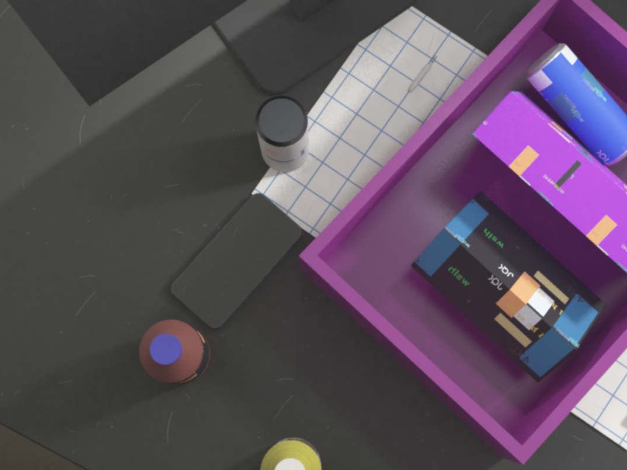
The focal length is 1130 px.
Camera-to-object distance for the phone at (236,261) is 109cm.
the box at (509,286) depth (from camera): 100cm
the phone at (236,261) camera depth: 109cm
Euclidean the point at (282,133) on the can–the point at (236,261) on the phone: 16cm
